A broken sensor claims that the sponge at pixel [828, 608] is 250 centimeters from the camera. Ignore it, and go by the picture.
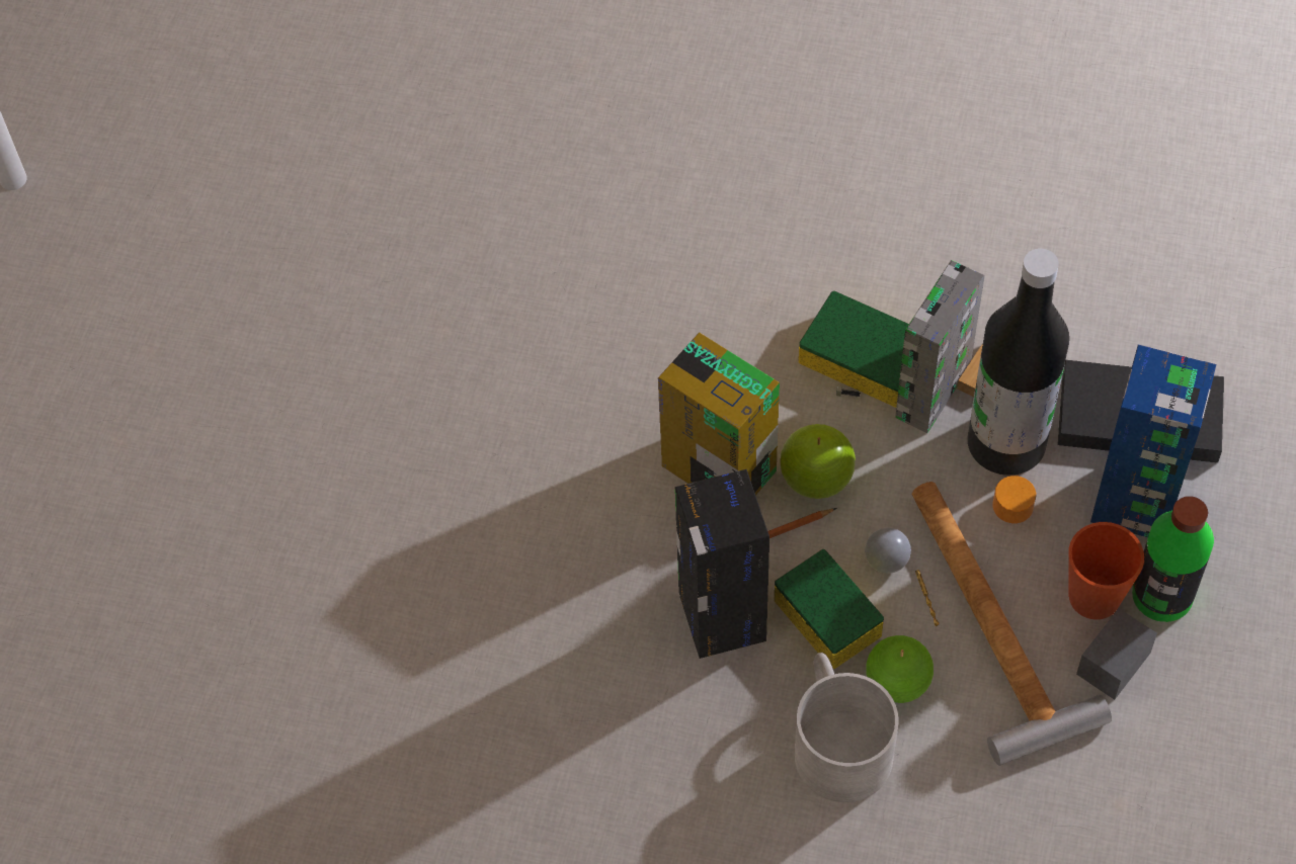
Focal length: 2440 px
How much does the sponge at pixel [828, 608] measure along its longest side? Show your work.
Distance ~ 223.4 cm
Opposite edges: (793, 567), (862, 648)
Span in pixels = sqrt((862 - 793)**2 + (648 - 567)**2) = 106 px
Real span = distance * span in pixels / focal length = 223.4 * 106 / 2440 = 9.7 cm
